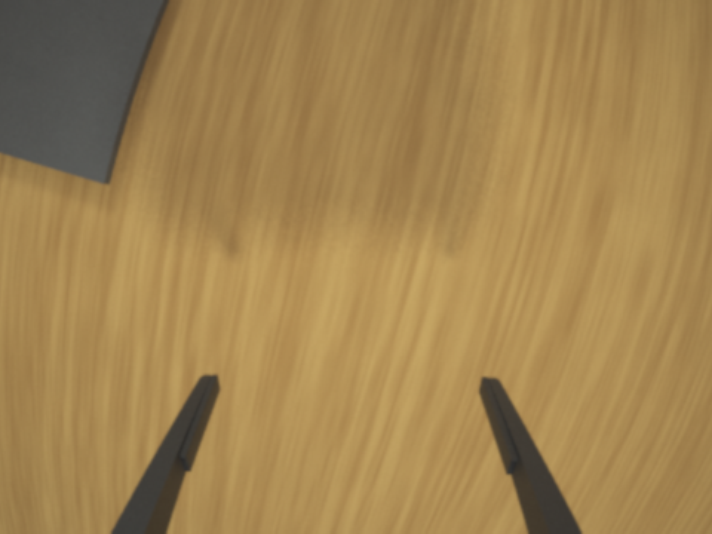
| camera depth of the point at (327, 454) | 0.156 m |
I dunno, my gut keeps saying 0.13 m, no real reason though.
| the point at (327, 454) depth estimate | 0.156 m |
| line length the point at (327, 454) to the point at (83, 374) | 0.098 m |
